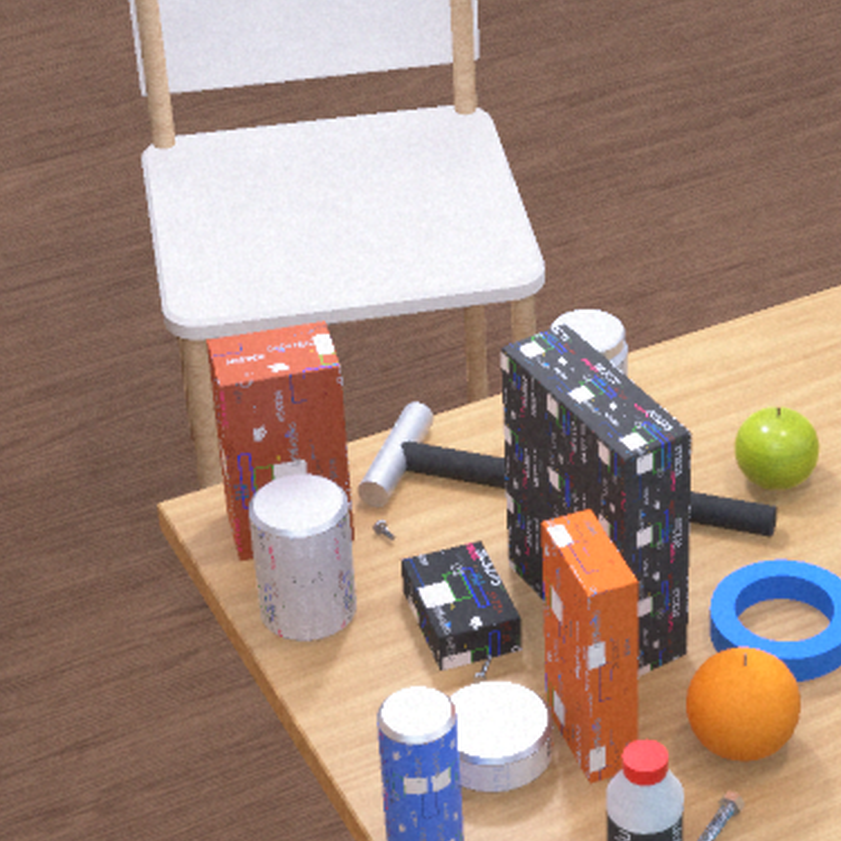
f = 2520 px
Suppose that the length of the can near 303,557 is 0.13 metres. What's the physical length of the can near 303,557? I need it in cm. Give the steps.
Actual size ~ 13.0 cm (from the question)
No estimate is needed, so the answer is 13.0 cm.
